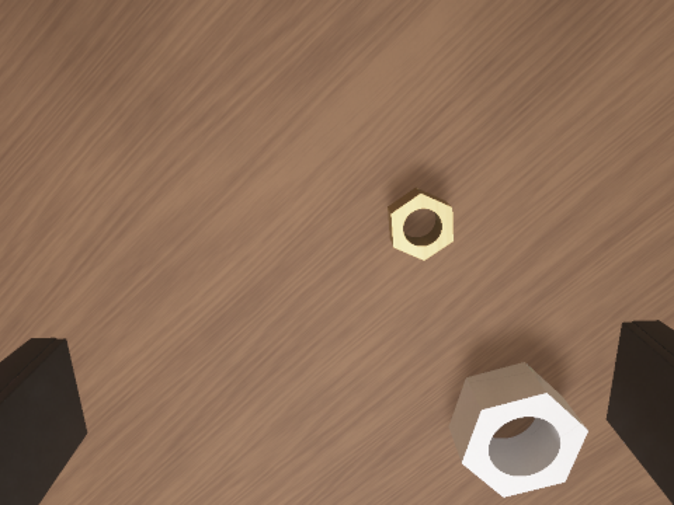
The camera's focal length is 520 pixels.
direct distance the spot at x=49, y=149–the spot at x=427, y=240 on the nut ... 0.12 m
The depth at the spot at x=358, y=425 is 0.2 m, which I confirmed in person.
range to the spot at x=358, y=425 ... 0.2 m
